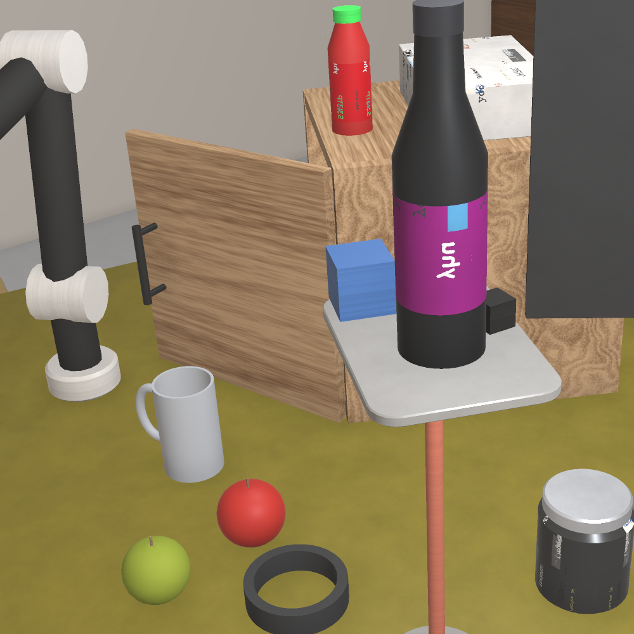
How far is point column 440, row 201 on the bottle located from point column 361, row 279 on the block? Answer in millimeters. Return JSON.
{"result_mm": 126}

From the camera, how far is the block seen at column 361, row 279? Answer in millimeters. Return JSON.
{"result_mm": 750}

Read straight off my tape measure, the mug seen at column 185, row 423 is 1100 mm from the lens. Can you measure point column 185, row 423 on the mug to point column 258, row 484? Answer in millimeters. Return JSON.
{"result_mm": 122}

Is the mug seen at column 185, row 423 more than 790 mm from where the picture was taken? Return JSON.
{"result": true}

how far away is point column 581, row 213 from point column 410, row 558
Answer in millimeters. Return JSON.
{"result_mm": 392}

